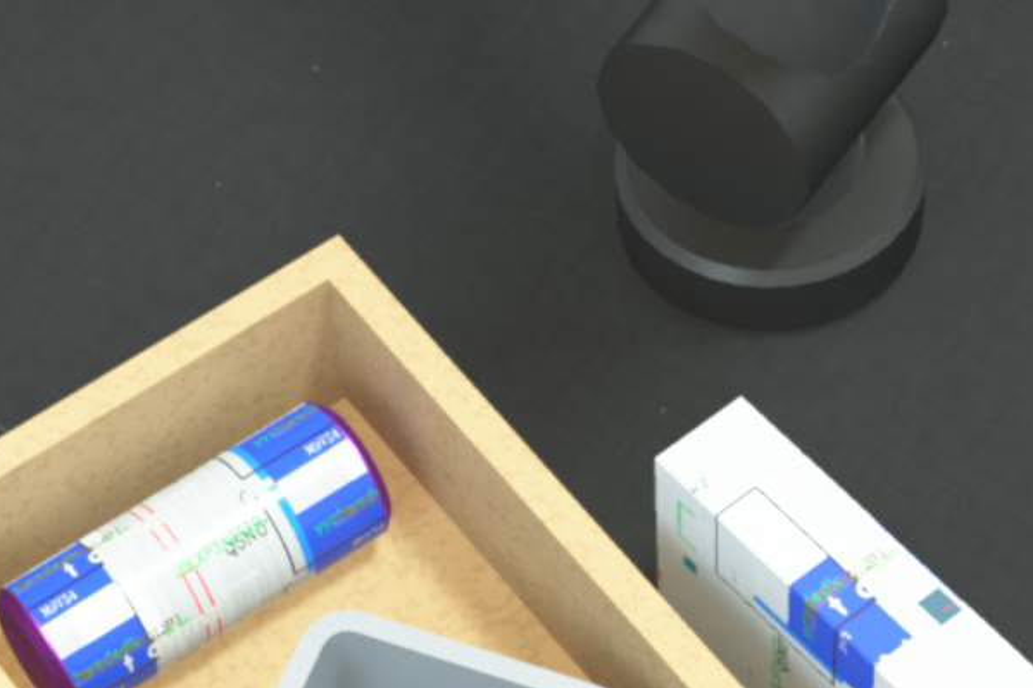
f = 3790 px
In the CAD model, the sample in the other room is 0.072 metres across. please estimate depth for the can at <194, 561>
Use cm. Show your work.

True size ≈ 5.2 cm
Edge pixels: (155, 495), (235, 624)
Size in the image = √((235 - 155)² + (624 - 495)²) = 152 px
Distance from the camera = focal length × true size / size in the image = 3790 × 5.2 / 152 = 129.7 cm
